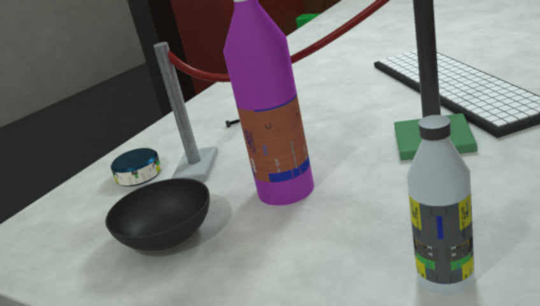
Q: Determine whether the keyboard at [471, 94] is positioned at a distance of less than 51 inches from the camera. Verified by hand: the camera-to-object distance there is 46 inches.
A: Yes.
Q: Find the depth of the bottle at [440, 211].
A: About 26 inches.
